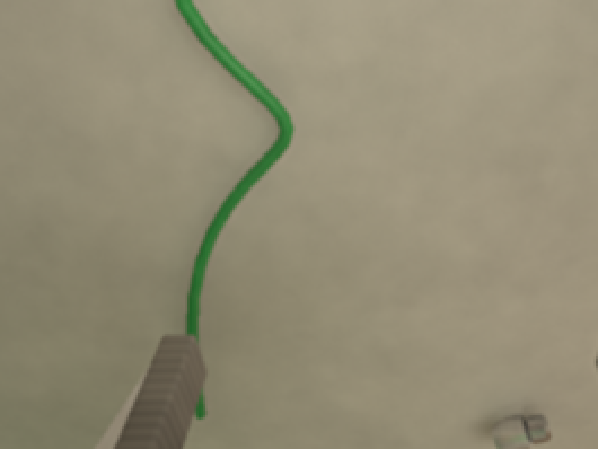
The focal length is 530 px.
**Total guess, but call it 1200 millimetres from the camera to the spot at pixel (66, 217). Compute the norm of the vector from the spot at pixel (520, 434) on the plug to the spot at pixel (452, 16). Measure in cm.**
25.6 cm

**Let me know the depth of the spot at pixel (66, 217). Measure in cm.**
27.2 cm

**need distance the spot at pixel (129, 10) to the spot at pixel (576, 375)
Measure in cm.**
30.2 cm

